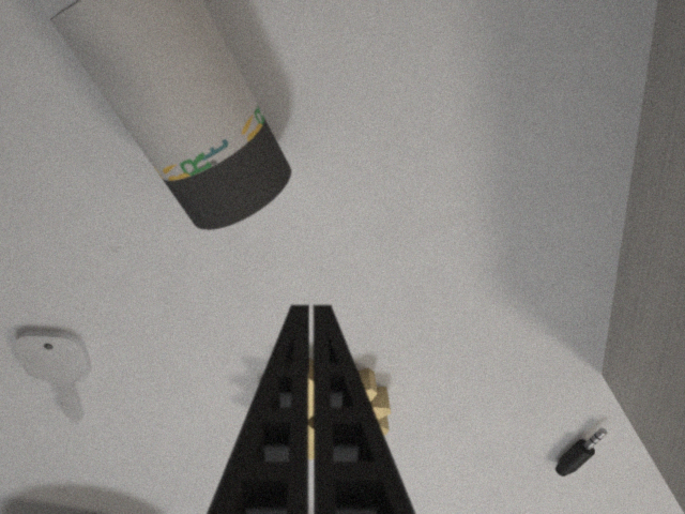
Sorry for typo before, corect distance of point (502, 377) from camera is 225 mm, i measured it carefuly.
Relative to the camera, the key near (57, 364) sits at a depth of 204 mm.
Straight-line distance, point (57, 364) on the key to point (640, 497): 309 mm.
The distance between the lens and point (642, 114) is 155 mm.
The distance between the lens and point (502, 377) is 225 mm.
